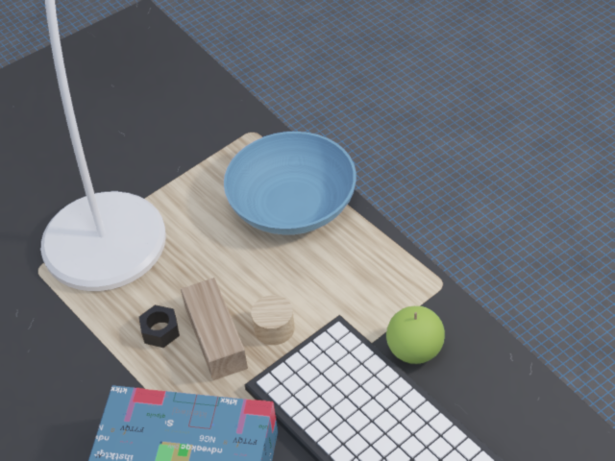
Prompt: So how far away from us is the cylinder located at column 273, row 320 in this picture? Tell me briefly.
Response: About 1.199 meters from the camera.

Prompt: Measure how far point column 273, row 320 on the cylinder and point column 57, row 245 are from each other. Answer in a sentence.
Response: I'd say 0.28 meters.

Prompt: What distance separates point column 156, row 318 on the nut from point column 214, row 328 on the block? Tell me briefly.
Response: roughly 0.082 meters

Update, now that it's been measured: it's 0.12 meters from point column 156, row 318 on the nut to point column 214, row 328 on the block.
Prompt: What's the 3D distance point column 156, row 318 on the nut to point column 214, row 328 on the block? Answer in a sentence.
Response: I'll go with the given 0.12 meters.

